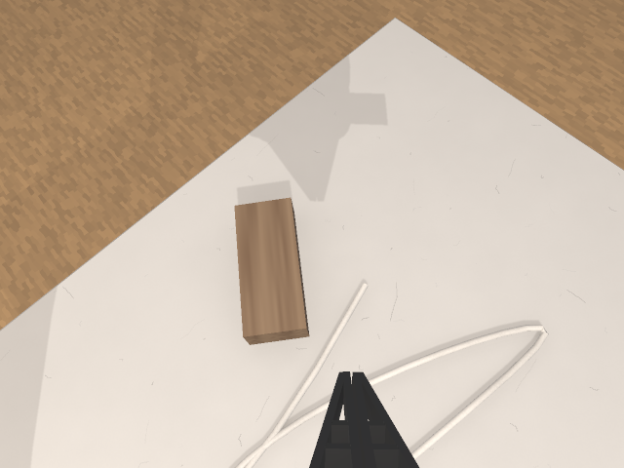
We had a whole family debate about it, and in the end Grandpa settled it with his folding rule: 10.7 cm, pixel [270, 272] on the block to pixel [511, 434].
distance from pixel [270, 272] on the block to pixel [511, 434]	10.7 cm
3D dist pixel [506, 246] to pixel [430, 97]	8.3 cm
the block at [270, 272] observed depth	20.1 cm
